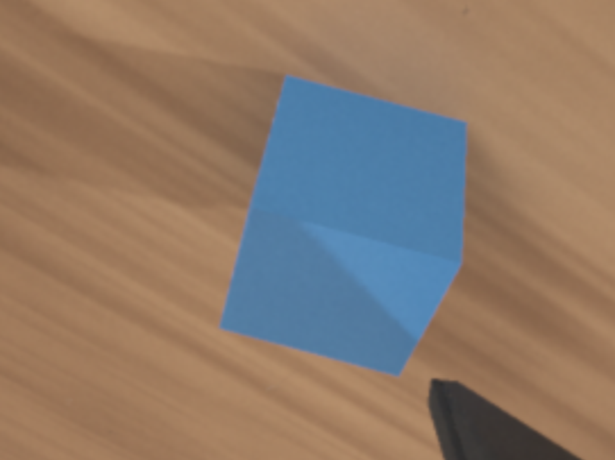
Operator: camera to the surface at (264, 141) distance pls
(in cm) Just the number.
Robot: 15.5
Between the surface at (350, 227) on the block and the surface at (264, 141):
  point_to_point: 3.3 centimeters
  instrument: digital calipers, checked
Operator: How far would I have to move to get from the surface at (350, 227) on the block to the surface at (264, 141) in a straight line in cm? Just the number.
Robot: 3.3
